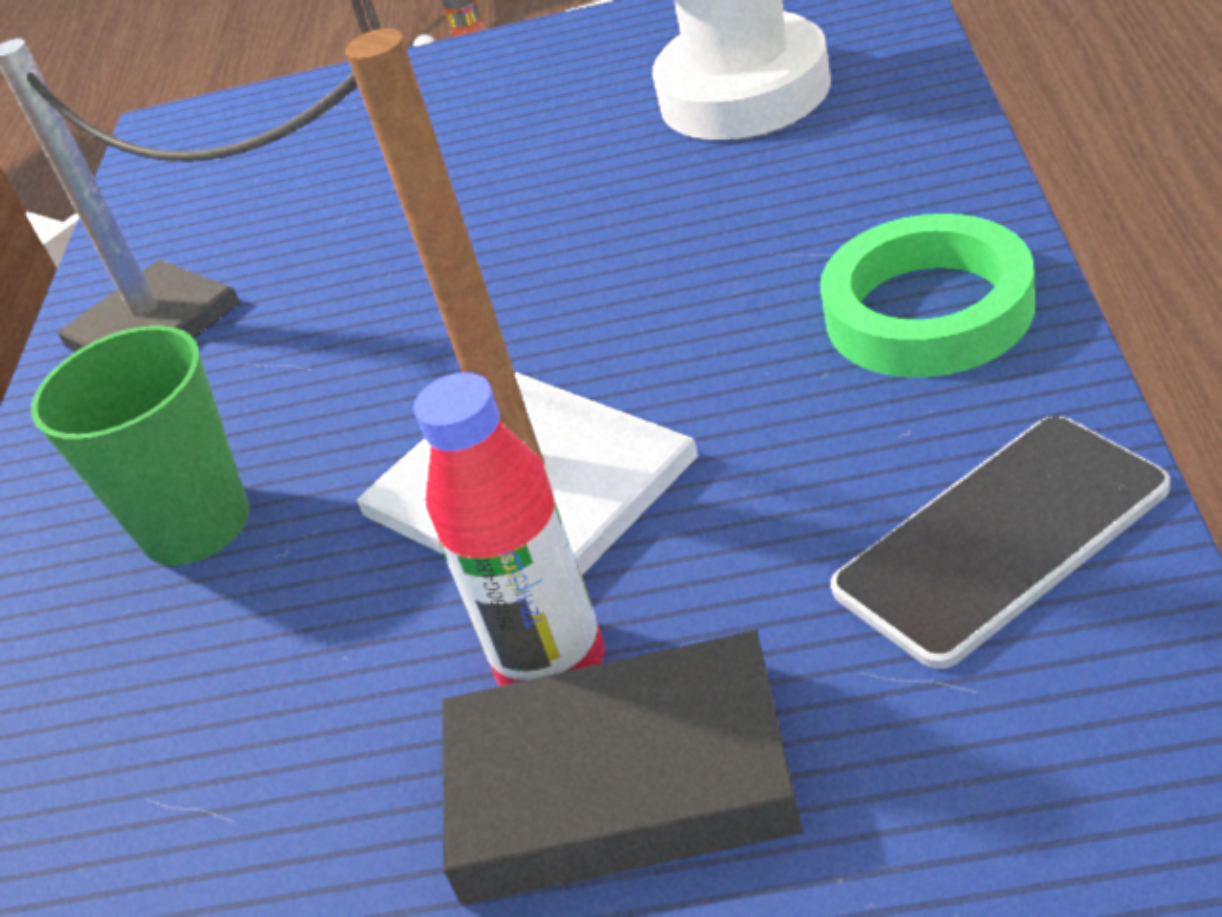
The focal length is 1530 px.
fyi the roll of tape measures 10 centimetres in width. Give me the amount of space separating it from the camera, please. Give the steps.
Real size = 10.0 cm (given)
Endpoints: (824, 302), (1033, 288)
Size in the image = √((1033 - 824)² + (302 - 288)²) = 209 px
Distance from the camera = focal length · real size / size in the image = 1530 · 10.0 / 209 = 73.2 cm
